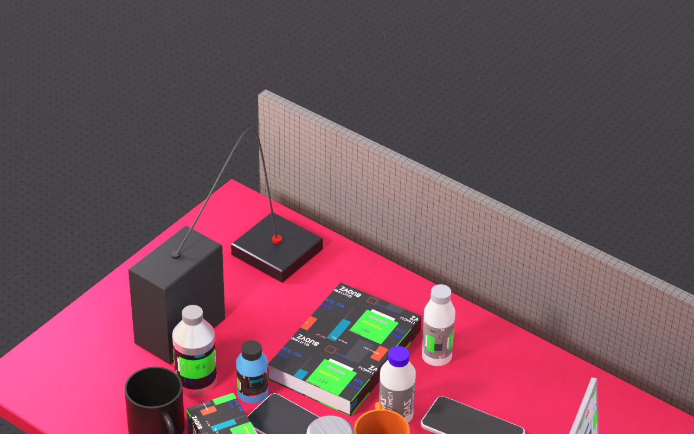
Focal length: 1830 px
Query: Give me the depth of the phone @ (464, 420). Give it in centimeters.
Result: About 269 cm.
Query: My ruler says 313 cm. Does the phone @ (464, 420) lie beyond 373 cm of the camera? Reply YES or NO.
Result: NO.
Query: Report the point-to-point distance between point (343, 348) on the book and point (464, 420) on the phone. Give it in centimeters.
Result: About 25 cm.
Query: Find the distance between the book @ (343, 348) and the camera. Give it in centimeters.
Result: About 322 cm.
